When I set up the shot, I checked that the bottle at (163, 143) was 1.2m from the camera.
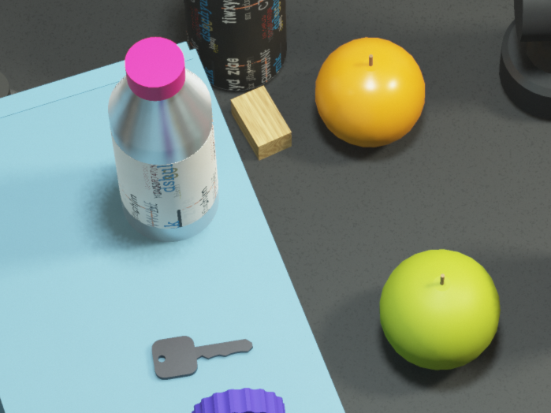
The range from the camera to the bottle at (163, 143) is 1.2m.
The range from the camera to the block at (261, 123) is 1.5m.
